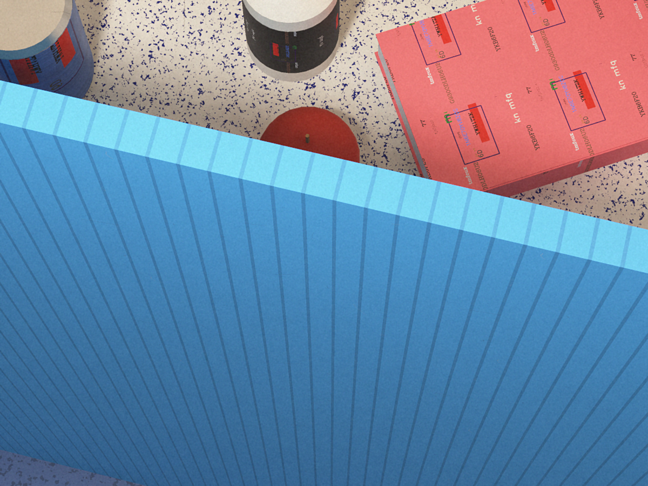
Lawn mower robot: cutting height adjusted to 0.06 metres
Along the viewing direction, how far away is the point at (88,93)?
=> 1.147 metres or so.
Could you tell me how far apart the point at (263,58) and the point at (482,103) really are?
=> About 0.15 metres, straight-line.
